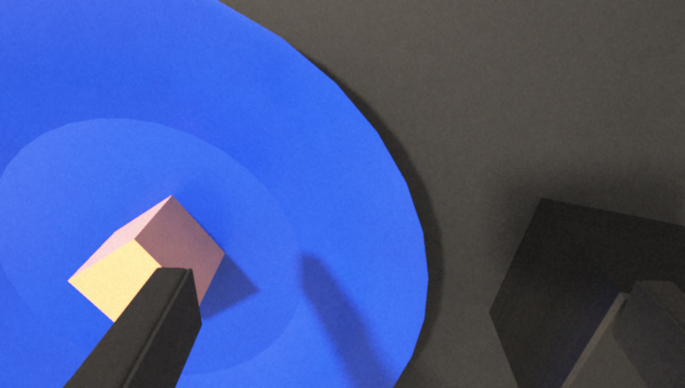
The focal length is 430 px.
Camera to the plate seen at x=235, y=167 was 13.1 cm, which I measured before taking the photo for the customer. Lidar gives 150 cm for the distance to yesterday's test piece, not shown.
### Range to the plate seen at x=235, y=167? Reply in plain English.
You said it's 13.1 cm.

